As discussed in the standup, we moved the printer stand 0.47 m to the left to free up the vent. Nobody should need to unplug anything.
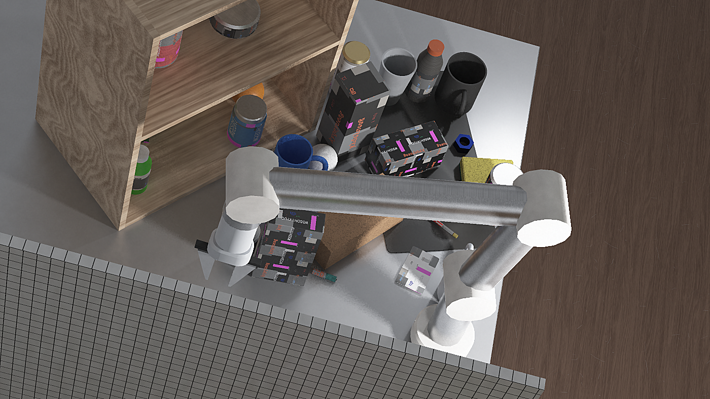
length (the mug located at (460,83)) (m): 0.12
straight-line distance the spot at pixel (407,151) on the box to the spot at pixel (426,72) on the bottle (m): 0.17
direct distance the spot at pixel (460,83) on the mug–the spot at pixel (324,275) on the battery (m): 0.47
